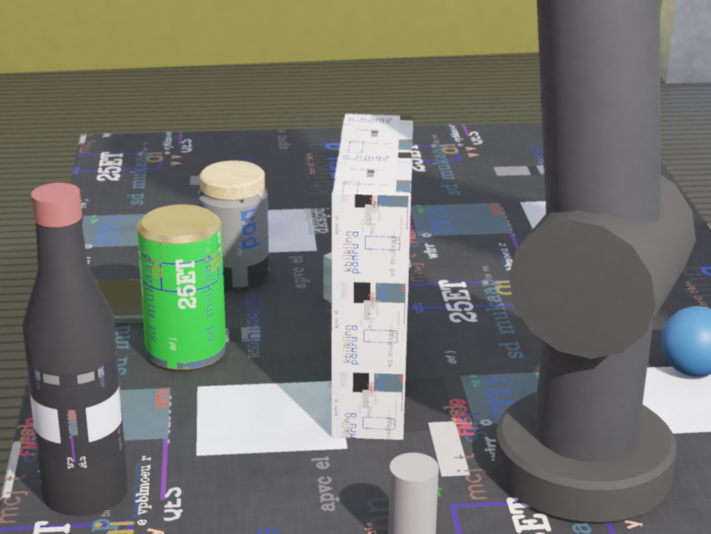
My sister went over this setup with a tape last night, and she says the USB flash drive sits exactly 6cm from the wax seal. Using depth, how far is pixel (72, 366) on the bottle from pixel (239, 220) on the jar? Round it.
34cm
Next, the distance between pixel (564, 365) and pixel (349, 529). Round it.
18cm
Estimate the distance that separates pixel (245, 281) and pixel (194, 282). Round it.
16cm
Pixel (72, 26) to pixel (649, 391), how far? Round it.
324cm
